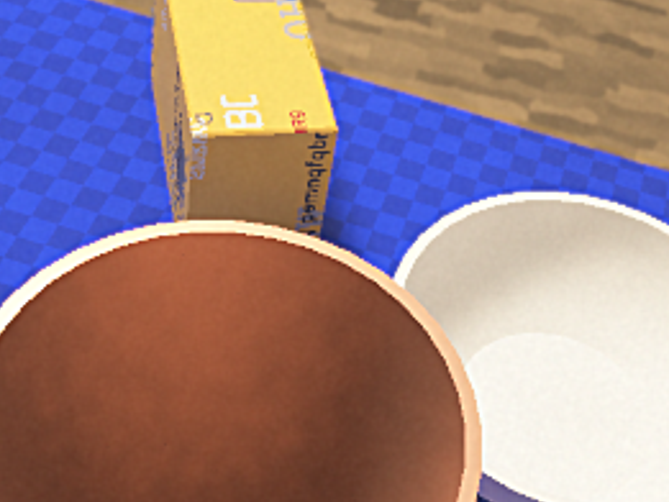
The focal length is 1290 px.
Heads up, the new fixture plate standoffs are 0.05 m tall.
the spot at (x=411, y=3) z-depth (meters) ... 1.94
